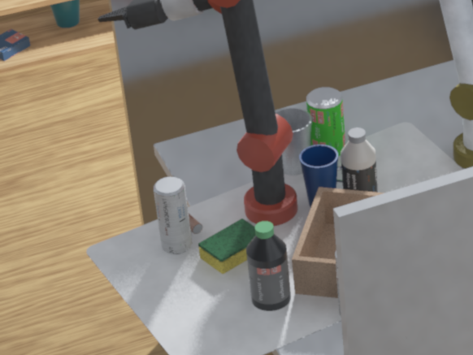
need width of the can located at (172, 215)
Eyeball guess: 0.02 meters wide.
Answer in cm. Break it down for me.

Distance ≈ 331.4 cm
Edge pixels: (158, 217), (187, 213)
Size in the image = √((187 − 158)² + (217 − 213)²) = 29 px
Focal length ≈ 1940 px
Physical size = distance × size in the image / focal length = 331.4 × 29 / 1940 = 5.0 cm
